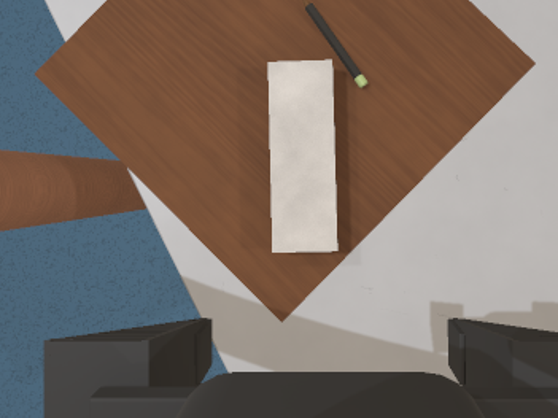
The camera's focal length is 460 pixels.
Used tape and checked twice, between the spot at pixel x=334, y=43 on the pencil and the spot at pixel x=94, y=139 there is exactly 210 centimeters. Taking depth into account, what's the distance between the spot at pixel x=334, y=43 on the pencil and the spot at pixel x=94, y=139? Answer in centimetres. 210 centimeters.
